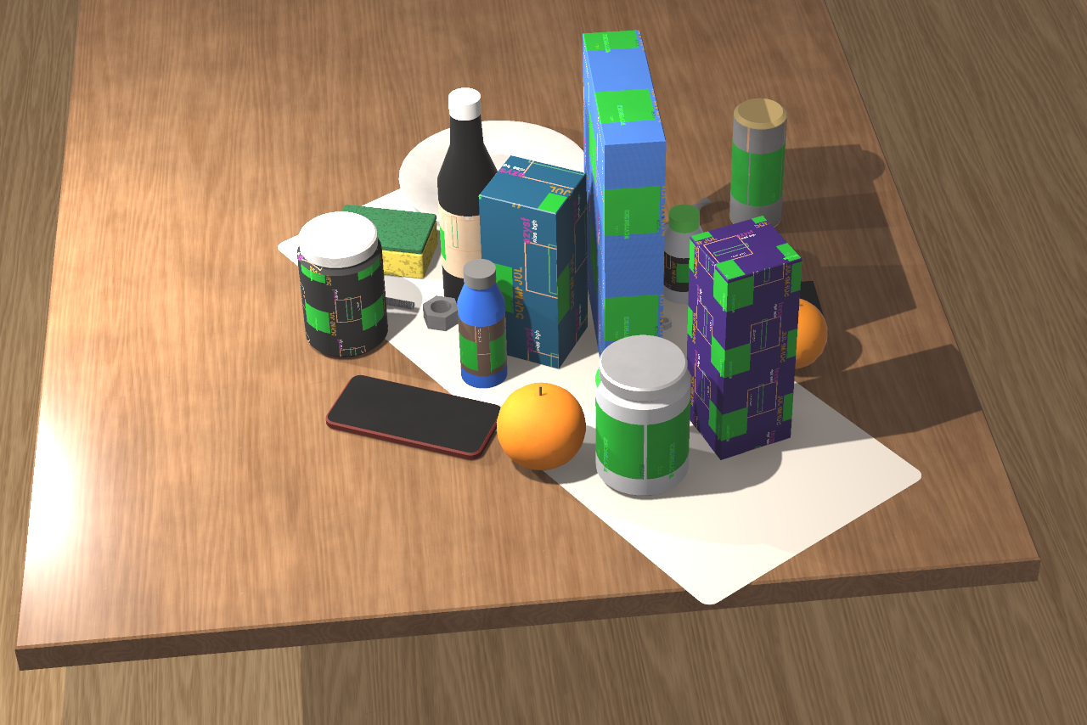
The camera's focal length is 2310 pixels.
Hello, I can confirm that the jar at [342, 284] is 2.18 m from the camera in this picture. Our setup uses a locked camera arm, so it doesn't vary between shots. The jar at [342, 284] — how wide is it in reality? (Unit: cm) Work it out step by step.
Depth ≈ 218.0 cm (your figure)
Edges: (300, 287), (384, 280)
Size in the image = √((384 - 300)² + (287 - 280)²) = 84 px
Real size = depth × size in the image / focal length = 218.0 × 84 / 2310 = 7.9 cm
